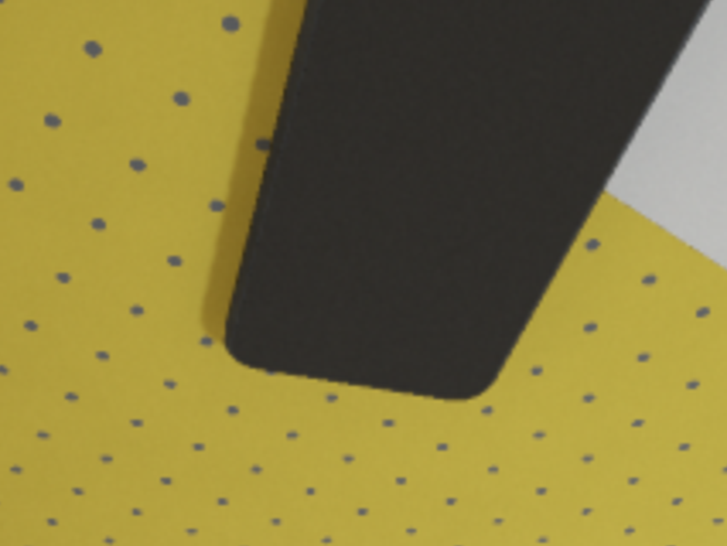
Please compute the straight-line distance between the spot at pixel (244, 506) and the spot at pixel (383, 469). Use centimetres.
4.6
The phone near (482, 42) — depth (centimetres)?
18.7
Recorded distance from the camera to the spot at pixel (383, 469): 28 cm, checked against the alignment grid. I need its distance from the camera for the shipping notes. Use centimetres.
28
